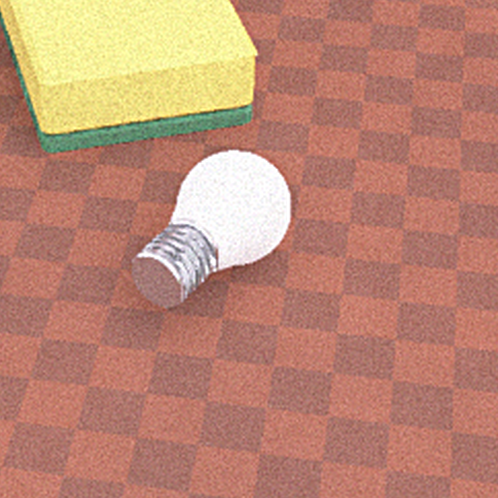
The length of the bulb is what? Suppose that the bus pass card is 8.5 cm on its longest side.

Roughly 4.7 cm at its longest.

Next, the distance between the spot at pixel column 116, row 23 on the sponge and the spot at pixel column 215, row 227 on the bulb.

Estimated: 9.3 cm.

